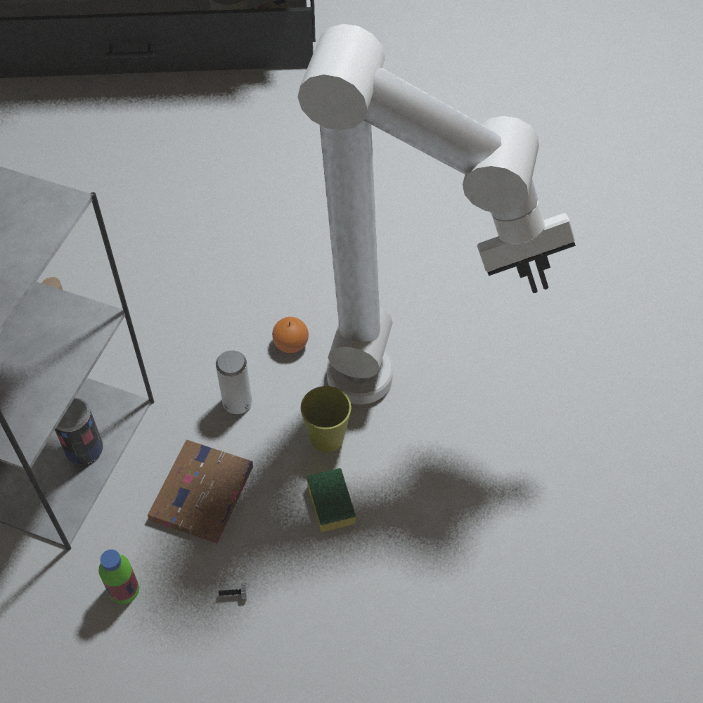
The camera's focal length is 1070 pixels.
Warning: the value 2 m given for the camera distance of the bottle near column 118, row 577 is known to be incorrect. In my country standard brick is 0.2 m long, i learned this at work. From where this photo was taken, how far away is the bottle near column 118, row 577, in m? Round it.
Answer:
1.6
